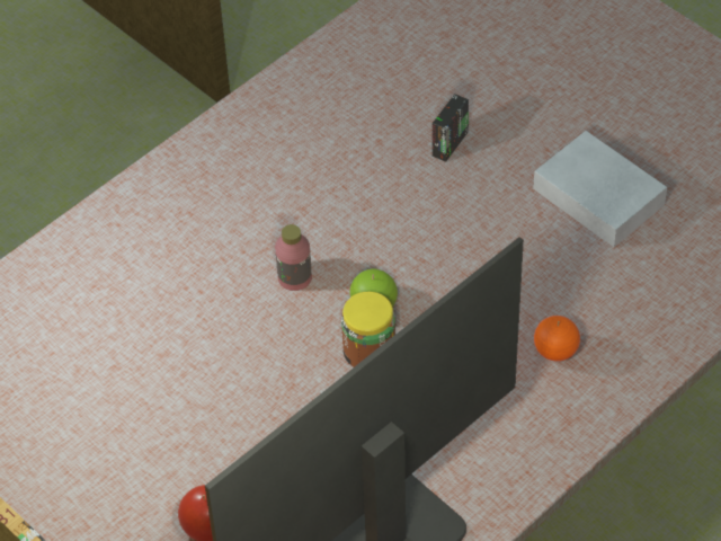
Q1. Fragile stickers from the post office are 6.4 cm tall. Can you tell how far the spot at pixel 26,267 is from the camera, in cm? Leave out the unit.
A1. 333

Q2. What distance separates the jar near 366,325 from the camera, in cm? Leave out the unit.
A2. 311

